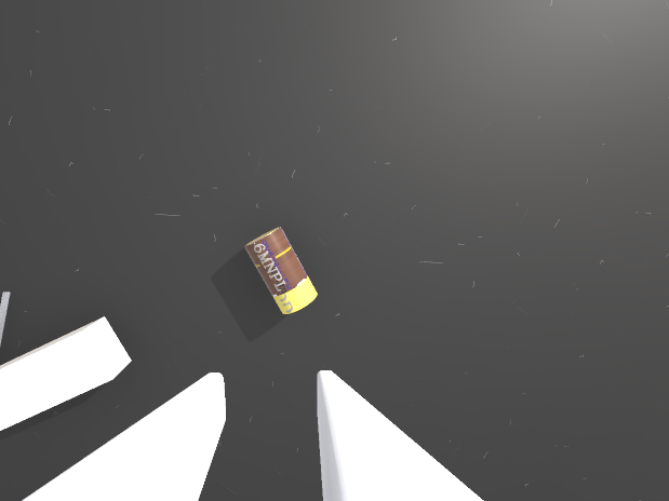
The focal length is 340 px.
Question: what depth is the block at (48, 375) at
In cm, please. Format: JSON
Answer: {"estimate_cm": 20.4}

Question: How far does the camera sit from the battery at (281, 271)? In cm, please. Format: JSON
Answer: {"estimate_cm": 20.4}

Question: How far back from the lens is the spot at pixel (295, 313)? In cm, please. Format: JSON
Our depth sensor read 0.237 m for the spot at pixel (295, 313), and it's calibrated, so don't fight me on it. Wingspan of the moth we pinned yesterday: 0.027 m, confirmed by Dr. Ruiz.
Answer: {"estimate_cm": 23.7}

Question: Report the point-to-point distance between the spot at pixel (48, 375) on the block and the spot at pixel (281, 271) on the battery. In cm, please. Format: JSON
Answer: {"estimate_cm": 16.4}

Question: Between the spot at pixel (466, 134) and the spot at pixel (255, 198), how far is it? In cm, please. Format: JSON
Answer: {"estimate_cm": 14.2}

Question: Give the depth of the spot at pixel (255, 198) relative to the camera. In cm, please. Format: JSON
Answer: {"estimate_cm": 22}

